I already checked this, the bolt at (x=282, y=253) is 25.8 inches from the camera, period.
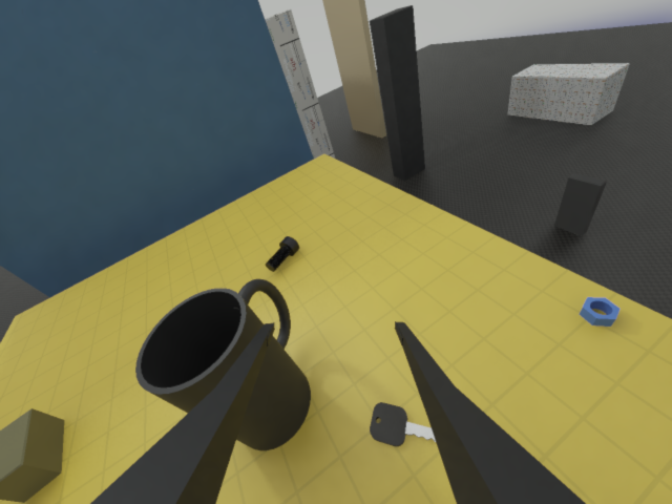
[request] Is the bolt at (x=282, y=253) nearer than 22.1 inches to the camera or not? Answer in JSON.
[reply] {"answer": false}
